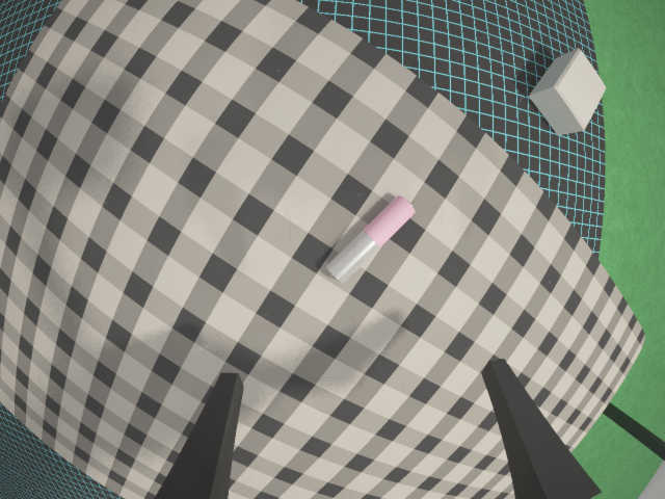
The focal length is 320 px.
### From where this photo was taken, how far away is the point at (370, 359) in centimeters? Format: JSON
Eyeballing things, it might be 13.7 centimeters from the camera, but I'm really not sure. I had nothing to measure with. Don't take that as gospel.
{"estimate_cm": 15}

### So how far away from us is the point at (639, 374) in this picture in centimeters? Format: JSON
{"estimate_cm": 128.2}

